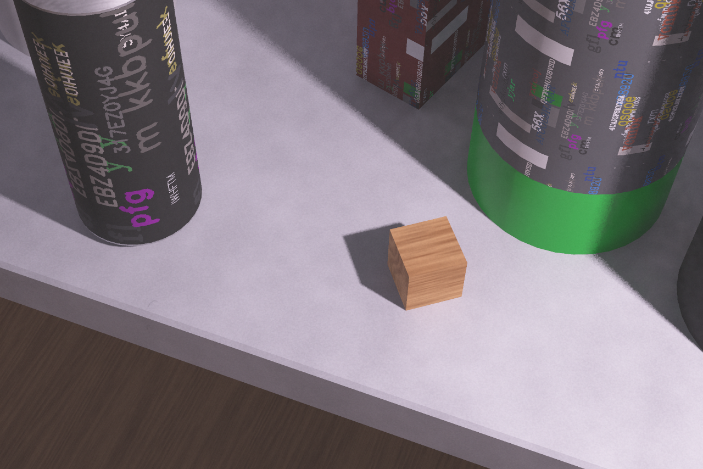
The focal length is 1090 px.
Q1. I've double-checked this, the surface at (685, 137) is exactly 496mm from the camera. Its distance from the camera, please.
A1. 496mm

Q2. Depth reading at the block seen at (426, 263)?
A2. around 503mm

